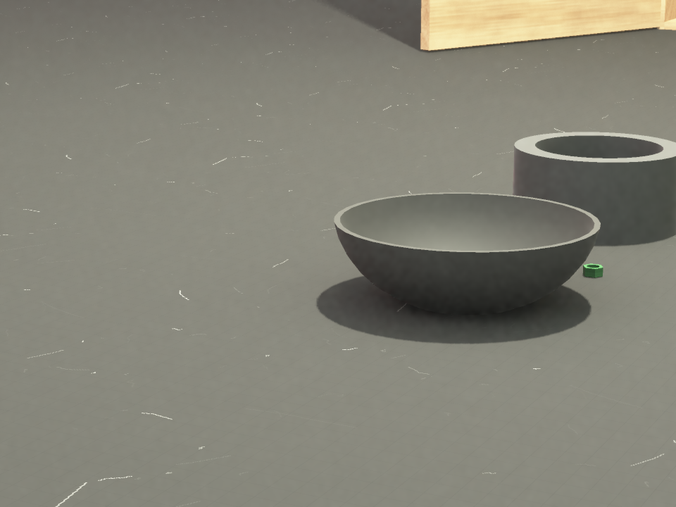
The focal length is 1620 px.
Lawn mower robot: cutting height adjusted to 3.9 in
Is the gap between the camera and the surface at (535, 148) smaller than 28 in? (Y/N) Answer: N.
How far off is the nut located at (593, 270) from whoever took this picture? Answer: Approximately 33.8 in.
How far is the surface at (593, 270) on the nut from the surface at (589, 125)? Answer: Approximately 19.2 in.
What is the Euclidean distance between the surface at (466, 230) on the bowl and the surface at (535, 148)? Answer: Approximately 4.6 in.
